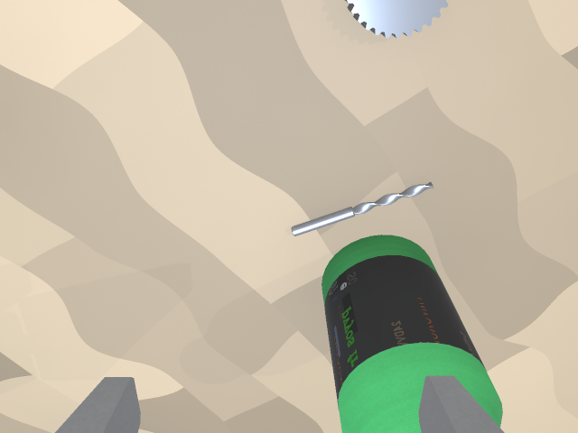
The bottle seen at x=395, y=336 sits 5.8 inches from the camera.
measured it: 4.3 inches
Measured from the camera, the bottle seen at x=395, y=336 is 4.3 inches away.
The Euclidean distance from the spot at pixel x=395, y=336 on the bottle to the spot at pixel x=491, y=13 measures 3.2 inches.
